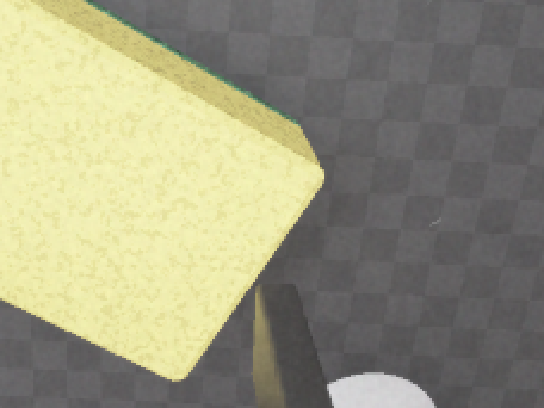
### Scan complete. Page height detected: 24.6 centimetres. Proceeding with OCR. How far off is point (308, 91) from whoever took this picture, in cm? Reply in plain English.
That's 18.7 centimetres.

